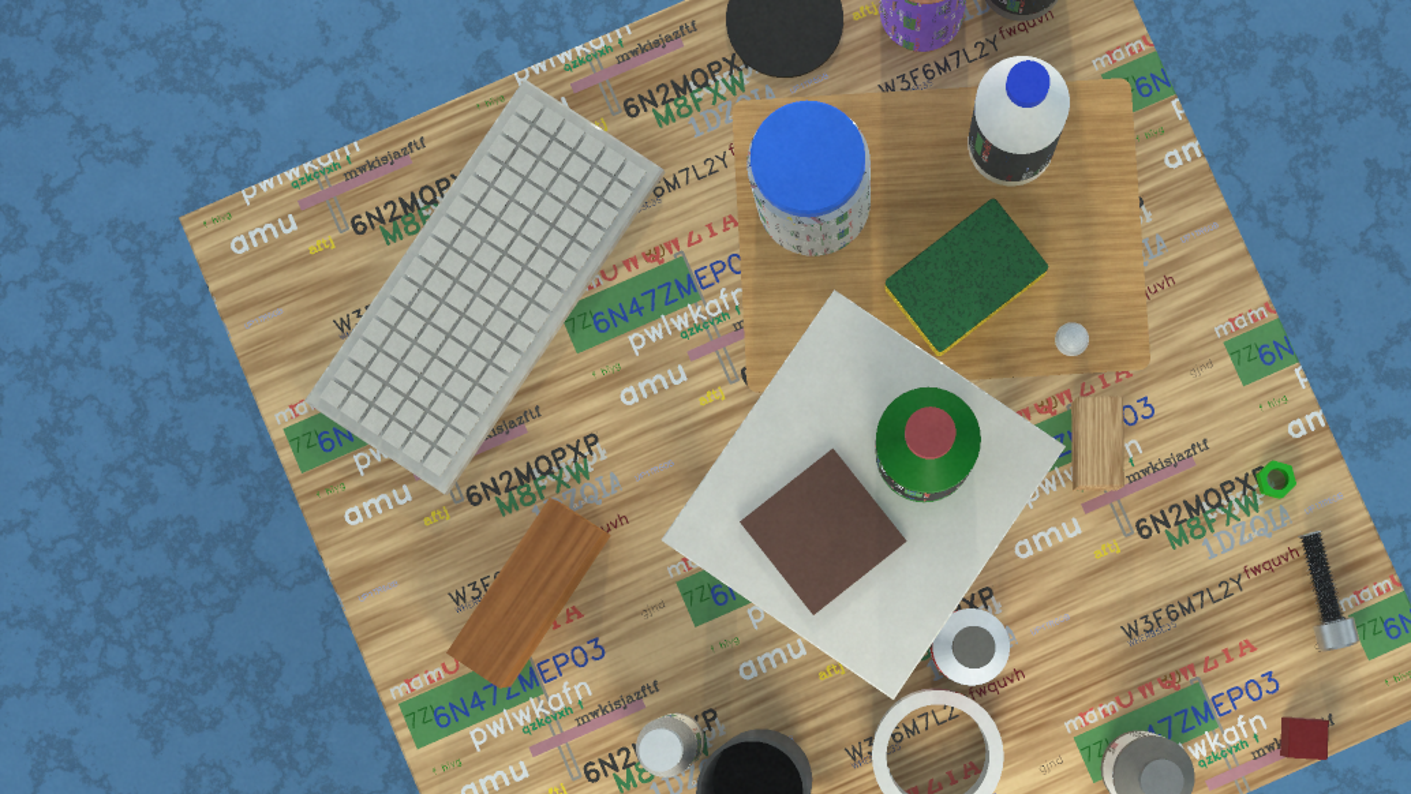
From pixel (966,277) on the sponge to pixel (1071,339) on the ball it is 0.09 m.
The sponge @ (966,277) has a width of 0.07 m.
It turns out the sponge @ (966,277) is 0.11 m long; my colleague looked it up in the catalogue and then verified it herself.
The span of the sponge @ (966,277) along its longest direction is 0.11 m.
